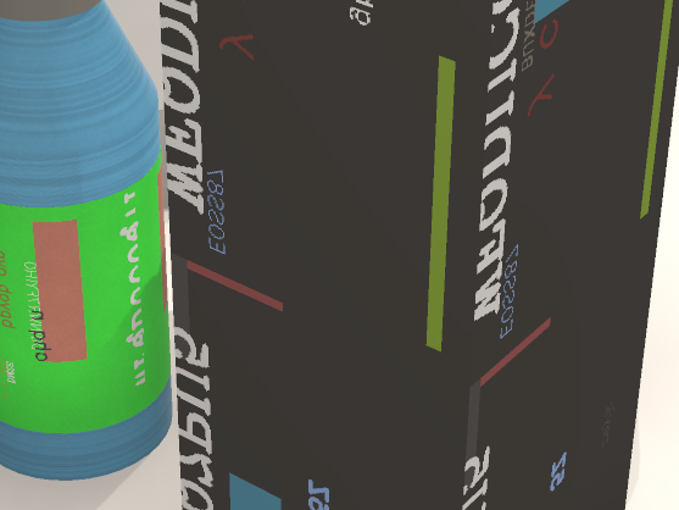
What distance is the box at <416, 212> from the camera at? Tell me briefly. Roughly 35.4 cm.
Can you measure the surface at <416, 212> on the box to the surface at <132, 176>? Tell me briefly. Just about 11.9 cm.
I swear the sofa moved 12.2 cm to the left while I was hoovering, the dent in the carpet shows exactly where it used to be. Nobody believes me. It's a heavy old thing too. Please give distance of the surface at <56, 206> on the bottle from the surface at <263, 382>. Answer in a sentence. That's roughly 7.6 cm.
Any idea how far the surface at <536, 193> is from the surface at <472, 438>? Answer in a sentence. I get 4.9 cm.
